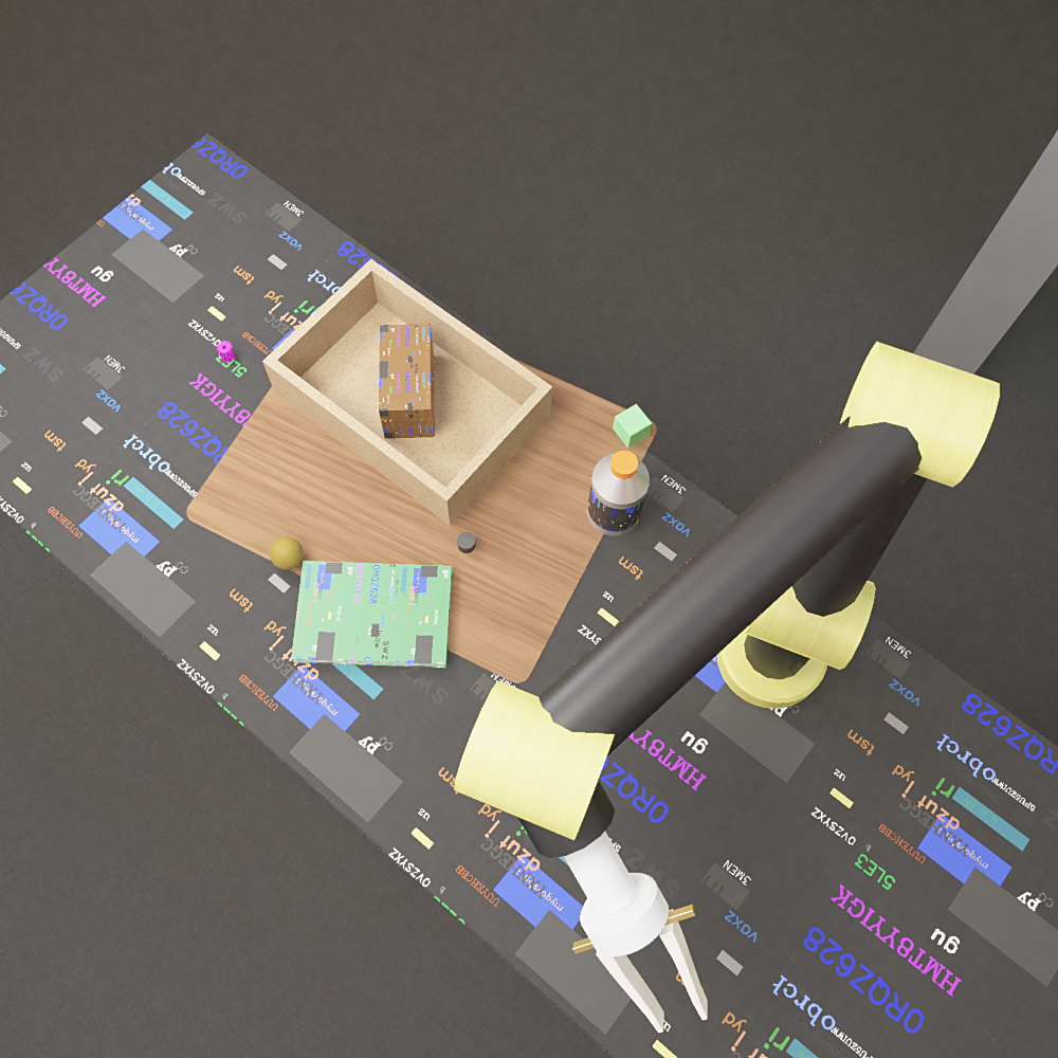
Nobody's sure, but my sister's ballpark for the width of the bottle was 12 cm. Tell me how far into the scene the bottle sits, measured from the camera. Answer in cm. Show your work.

True span ~ 6.4 cm
Edge pixels: (590, 485), (643, 500)
Apparent span = sqrt((643 - 590)**2 + (500 - 485)**2) = 55 px
Focal length ~ 1070 px
Distance from the camera = focal length * true span / apparent span = 1070 * 6.4 / 55 = 124.5 cm
